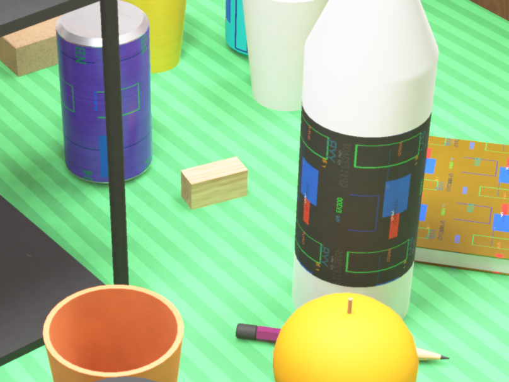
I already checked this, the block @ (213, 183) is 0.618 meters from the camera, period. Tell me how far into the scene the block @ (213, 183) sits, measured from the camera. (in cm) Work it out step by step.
Distance = 61.8 cm (from the question)
No estimate is needed, so the answer is 61.8 cm.
